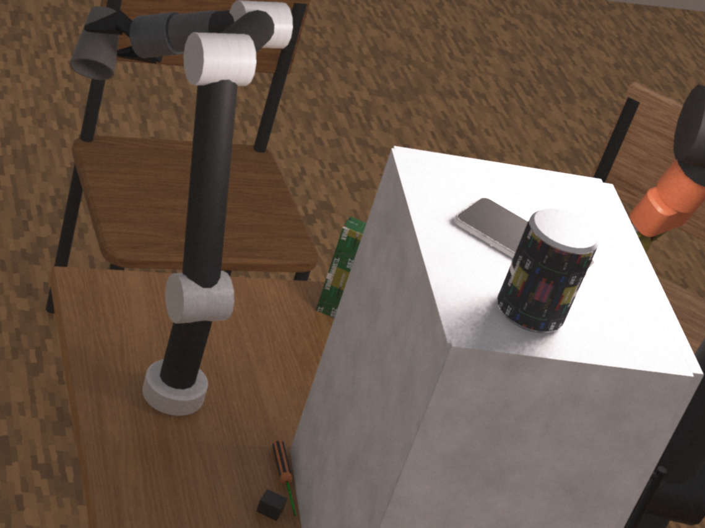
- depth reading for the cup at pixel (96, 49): 7.3 ft
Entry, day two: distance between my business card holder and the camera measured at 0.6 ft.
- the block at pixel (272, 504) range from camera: 6.3 ft
